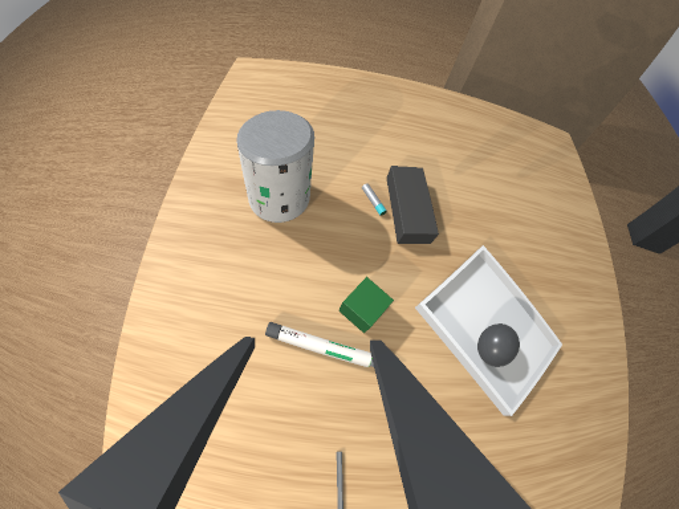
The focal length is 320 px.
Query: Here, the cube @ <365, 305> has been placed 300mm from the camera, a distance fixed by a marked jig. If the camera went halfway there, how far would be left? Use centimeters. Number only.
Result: 15
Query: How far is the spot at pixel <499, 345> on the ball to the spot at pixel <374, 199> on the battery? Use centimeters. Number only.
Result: 21.8
